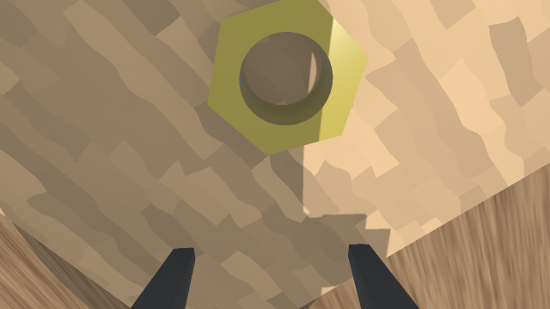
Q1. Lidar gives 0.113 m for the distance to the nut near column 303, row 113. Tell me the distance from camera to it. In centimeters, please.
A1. The camera sees the nut near column 303, row 113 at a depth of 11.3 centimeters.

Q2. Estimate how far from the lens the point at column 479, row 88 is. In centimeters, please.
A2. The camera depth at the point at column 479, row 88 is 12.7 centimeters.

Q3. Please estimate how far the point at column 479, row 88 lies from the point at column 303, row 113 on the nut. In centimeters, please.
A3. The vector from the point at column 303, row 113 on the nut to the point at column 479, row 88 has a length of 6.8 centimeters.

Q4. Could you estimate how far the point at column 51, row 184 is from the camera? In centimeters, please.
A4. Along the camera's viewing axis, the point at column 51, row 184 is 13.9 centimeters out.

